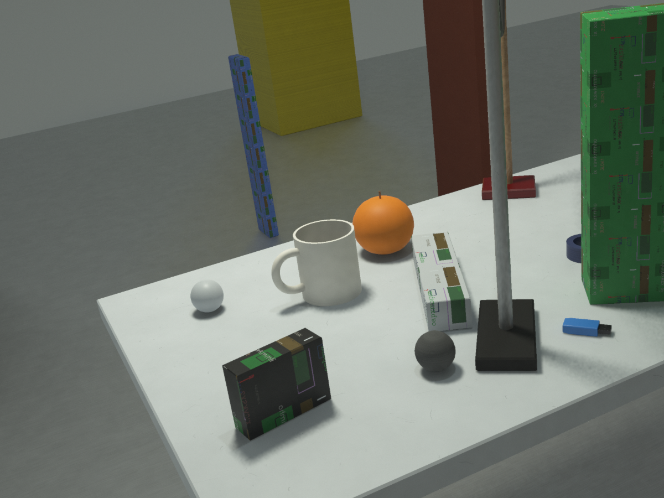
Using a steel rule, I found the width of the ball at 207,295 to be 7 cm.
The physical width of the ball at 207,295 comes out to 7 cm.
